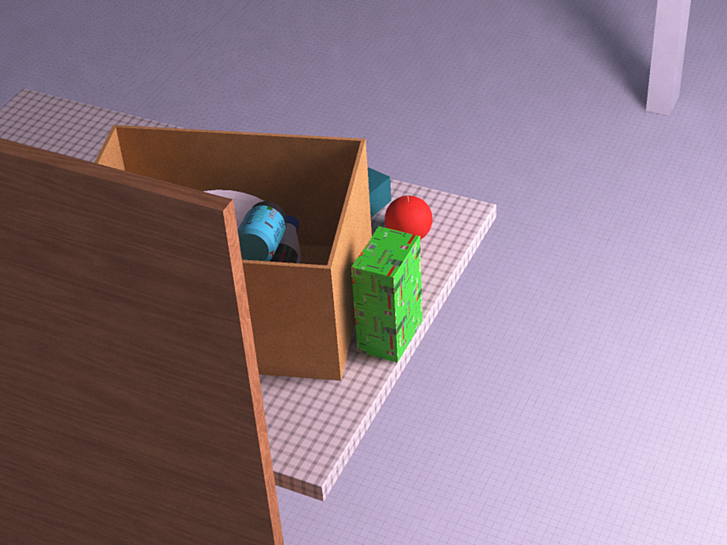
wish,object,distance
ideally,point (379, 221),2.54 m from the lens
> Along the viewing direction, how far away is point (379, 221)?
2.25 m
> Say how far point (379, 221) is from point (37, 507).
0.73 m
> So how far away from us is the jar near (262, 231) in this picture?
1.93 m
